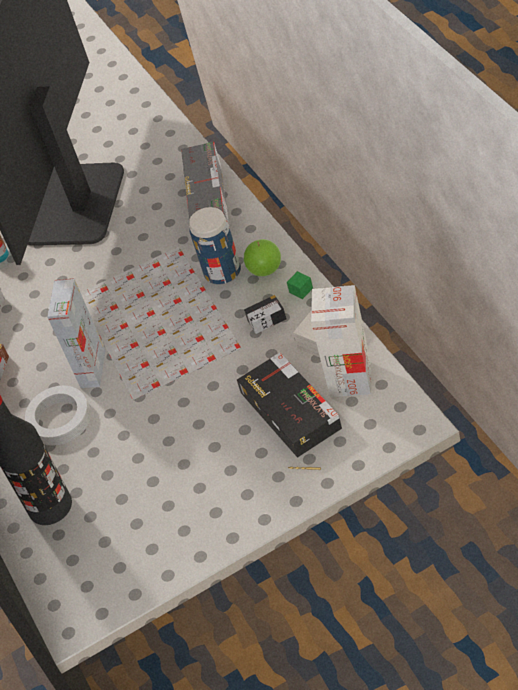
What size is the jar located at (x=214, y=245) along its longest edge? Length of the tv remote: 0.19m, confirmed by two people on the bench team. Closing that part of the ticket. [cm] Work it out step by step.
Depth ~ 253.9 cm
Edges: (203, 208), (225, 282)
Size in the image = sqrt((225 - 203)**2 + (282 - 208)**2) = 77 px
Focal length ~ 1410 px
Real size = depth * size in the image / focal length = 253.9 * 77 / 1410 = 13.9 cm
